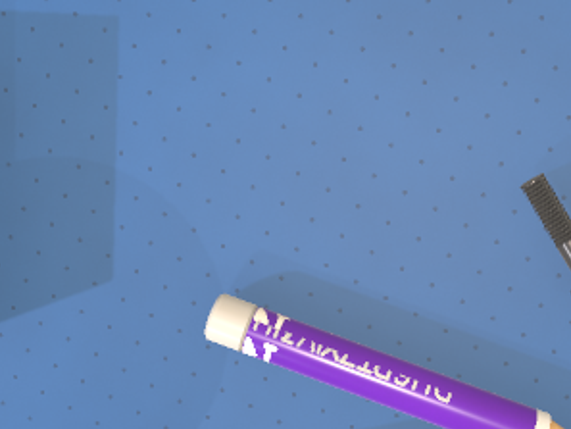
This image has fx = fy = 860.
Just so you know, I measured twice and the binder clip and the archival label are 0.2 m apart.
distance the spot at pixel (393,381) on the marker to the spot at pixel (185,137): 0.096 m
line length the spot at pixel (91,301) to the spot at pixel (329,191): 0.084 m
